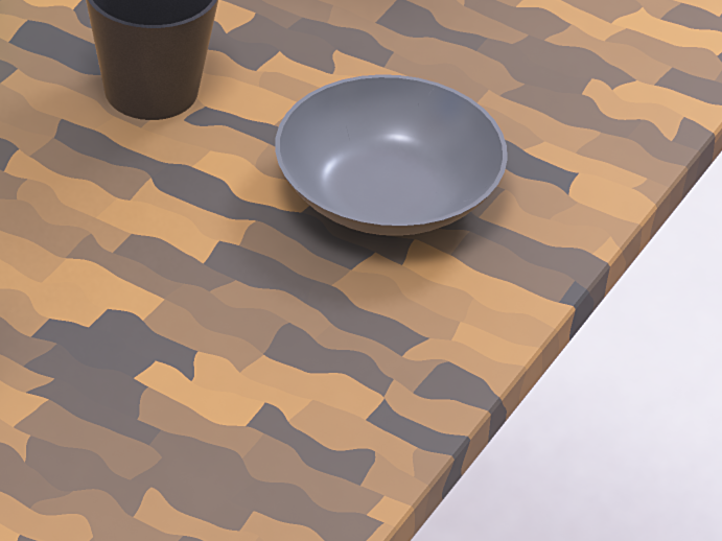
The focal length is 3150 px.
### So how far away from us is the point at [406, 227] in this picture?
198 cm

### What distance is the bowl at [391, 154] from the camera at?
208 cm

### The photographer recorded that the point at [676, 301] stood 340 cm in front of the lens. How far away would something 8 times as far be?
2720 cm

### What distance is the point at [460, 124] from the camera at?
215 cm

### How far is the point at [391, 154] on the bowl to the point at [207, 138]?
13 cm

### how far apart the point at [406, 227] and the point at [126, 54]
23 cm

